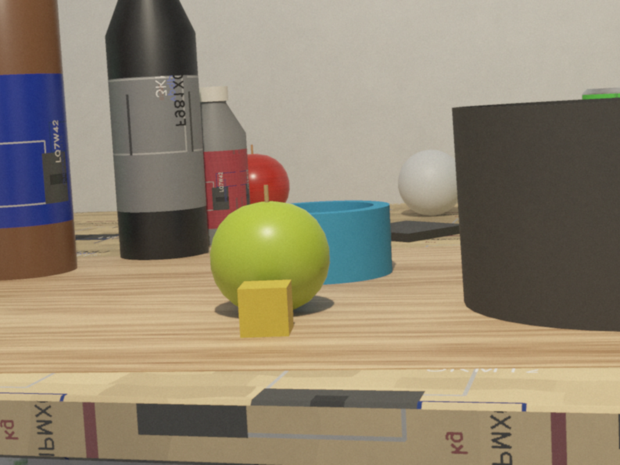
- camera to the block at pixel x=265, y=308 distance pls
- 60 cm.
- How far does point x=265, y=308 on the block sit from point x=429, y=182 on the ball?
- 56.9 cm.
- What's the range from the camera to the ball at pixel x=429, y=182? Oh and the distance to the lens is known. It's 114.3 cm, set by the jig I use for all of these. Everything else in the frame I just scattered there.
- 114.3 cm.
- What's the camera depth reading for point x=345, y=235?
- 76.4 cm.
